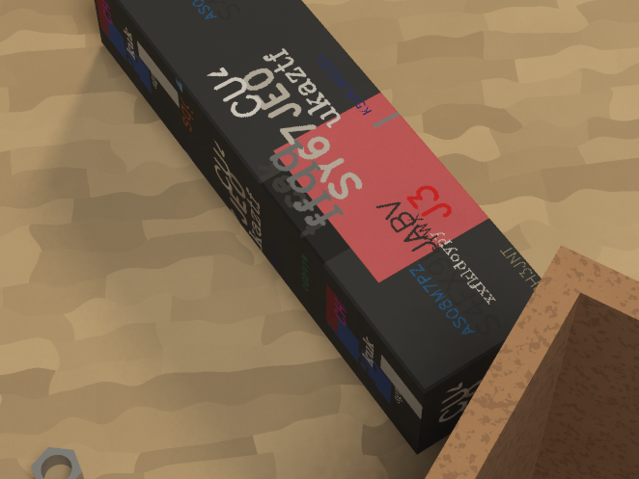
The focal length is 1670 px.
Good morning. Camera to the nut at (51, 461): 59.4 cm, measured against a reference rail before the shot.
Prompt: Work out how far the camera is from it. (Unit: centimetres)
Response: 59.4 cm

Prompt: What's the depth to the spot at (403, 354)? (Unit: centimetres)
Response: 56.4 cm

